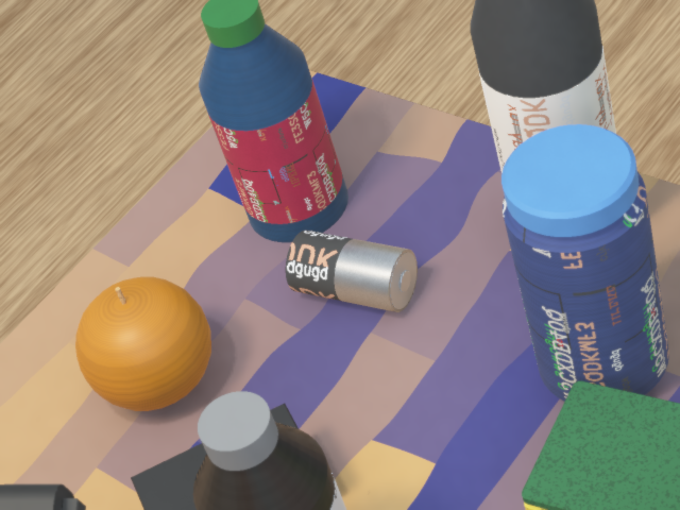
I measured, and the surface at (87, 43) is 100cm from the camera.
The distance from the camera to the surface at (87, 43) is 100cm.
